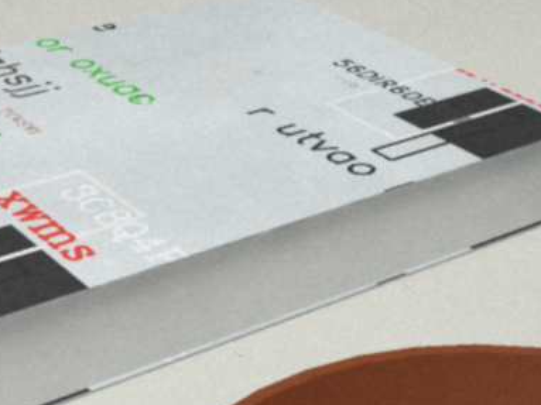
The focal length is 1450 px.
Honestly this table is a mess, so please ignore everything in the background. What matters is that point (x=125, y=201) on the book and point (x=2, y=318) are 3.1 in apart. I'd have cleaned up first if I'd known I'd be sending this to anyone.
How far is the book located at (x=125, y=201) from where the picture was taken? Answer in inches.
18.5 in

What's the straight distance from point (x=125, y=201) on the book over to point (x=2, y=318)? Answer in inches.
3.1 in

